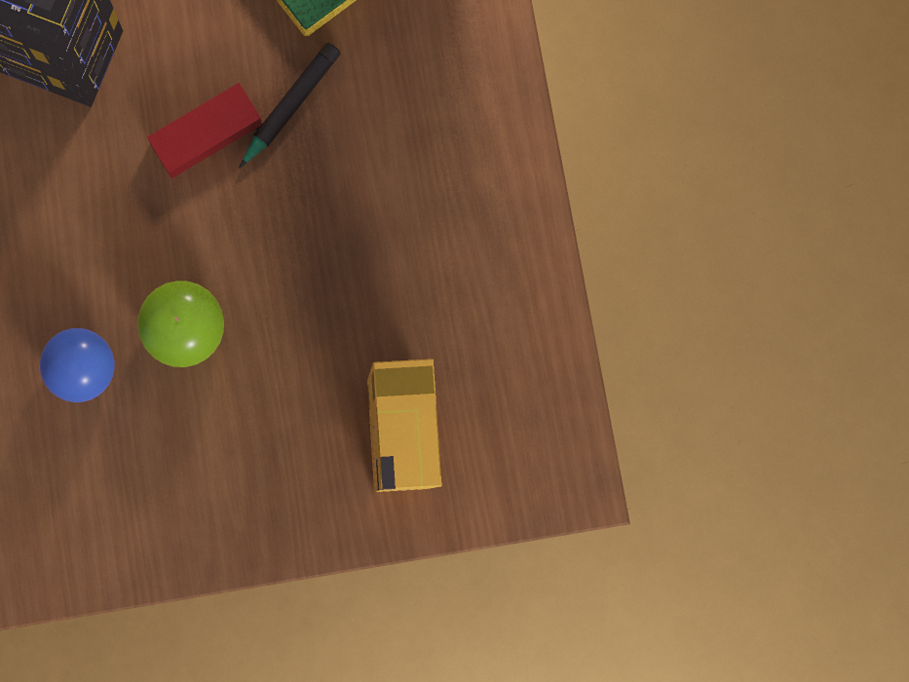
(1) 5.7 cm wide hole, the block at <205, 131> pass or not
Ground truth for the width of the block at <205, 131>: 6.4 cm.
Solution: No
